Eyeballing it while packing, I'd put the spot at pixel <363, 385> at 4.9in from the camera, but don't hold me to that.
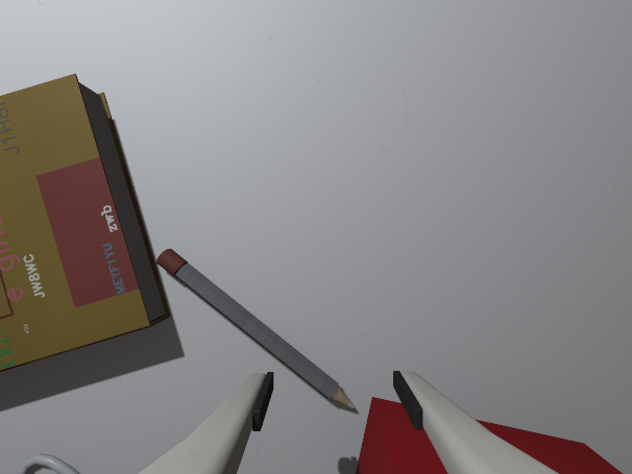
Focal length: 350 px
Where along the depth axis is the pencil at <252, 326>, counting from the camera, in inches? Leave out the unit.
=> 7.2
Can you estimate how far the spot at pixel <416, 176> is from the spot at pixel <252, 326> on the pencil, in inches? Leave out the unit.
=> 4.7
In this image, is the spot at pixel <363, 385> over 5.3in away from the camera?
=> Yes.
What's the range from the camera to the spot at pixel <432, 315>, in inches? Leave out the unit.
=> 7.5
